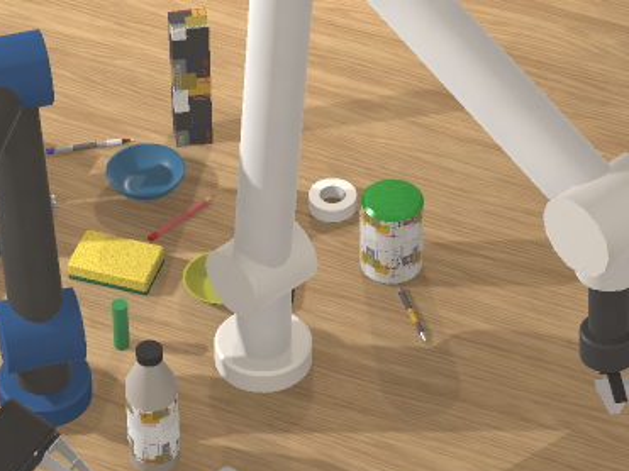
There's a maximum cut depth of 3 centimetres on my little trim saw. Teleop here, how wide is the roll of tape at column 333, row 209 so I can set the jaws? about 6 centimetres
